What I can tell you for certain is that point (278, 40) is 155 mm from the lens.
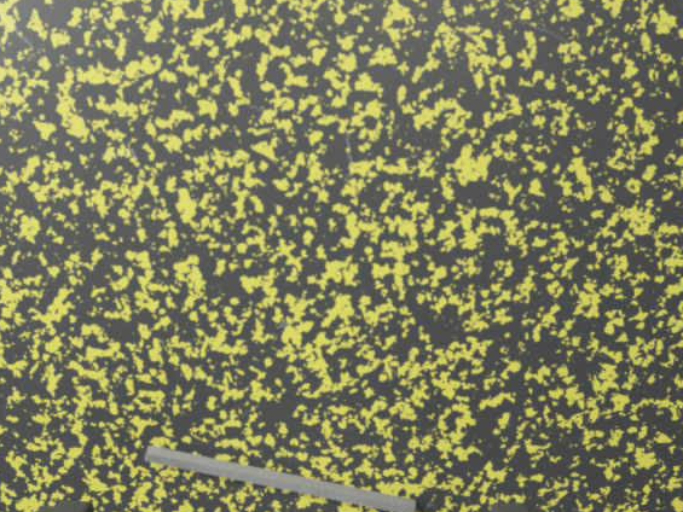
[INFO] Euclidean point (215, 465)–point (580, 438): 118 mm.
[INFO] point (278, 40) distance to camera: 155 mm.
